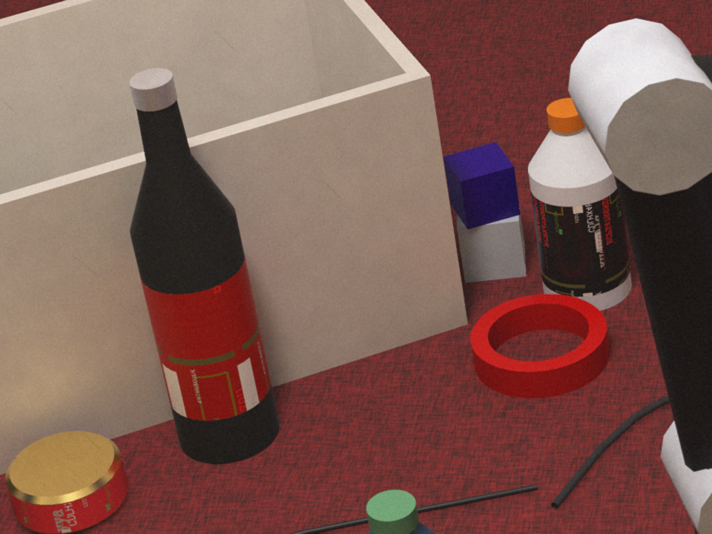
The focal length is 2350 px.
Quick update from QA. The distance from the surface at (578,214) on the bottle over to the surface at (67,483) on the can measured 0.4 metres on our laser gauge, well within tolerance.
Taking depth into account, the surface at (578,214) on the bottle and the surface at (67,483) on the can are 0.4 metres apart.
